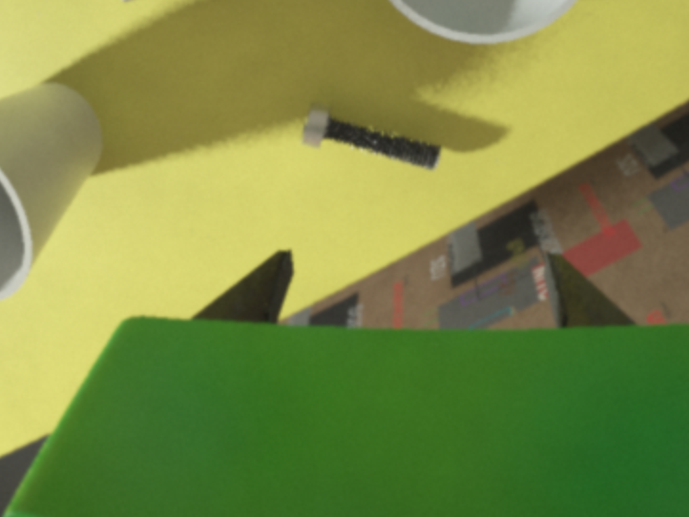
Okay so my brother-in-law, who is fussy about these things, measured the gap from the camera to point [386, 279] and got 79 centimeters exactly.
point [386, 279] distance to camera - 79 centimeters
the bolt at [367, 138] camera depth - 20 centimeters
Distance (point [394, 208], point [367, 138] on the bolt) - 3 centimeters
